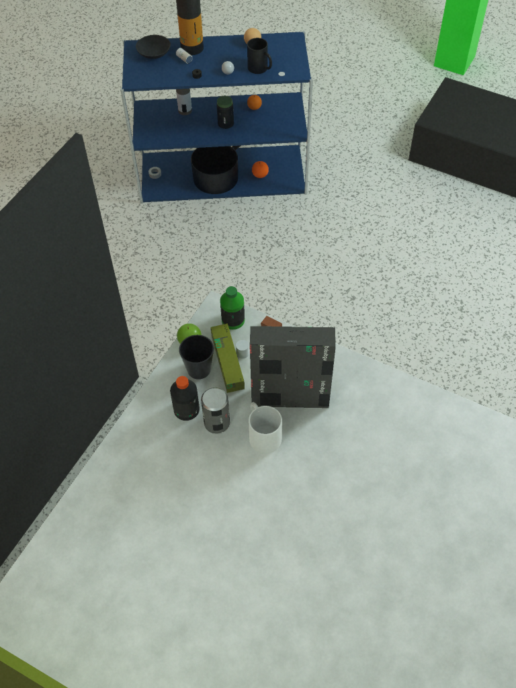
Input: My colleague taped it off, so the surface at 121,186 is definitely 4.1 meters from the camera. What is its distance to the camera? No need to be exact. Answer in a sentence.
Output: The depth is 4.1 meters.
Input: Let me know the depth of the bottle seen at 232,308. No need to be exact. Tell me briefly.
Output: Depth: 2.5 meters.
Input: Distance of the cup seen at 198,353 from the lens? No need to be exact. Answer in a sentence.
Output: The depth is 2.5 meters.
